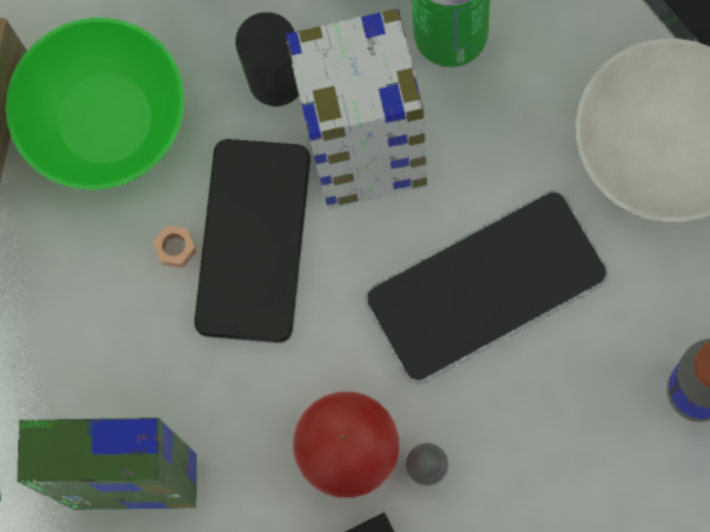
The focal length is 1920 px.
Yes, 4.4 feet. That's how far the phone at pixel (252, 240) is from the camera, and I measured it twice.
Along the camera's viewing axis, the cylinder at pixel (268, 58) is 4.2 feet out.
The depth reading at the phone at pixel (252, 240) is 4.4 feet.
